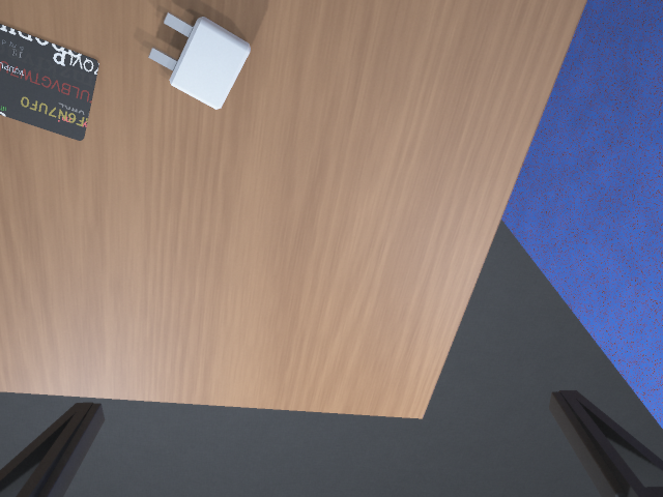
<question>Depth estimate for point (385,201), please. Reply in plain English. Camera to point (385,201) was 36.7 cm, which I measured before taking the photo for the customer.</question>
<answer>The camera is 36.7 cm from point (385,201).</answer>
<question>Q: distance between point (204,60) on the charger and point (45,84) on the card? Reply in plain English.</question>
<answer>9.5 cm</answer>
